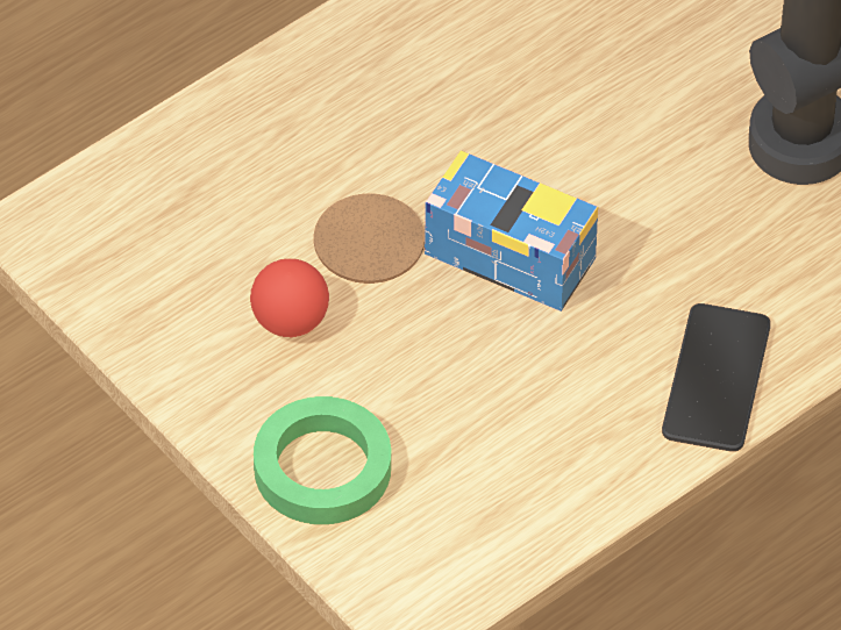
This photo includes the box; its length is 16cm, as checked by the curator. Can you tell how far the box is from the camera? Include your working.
True span = 16.0 cm (from the question)
Endpoints: (430, 196), (591, 264)
Span in pixels = √((591 − 430)² + (264 − 196)²) = 175 px
Focal length ≈ 5210 px
Depth = focal length × true span ÷ span in pixels = 5210 × 16.0 ÷ 175 = 476.3 cm
